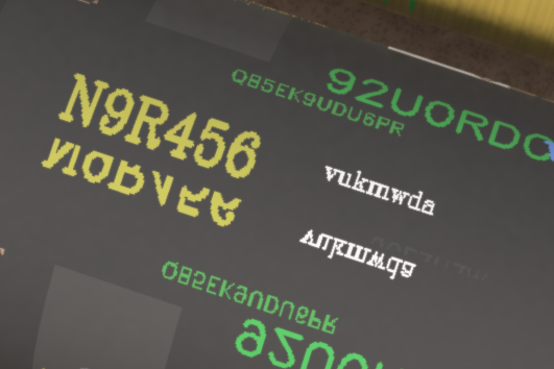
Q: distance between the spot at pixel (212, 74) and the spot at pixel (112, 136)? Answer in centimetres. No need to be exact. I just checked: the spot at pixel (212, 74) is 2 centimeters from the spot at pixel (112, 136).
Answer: 2 centimeters.
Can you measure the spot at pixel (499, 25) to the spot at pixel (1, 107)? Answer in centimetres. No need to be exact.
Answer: 10 centimeters.
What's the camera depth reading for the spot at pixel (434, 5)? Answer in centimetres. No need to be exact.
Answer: 52 centimeters.
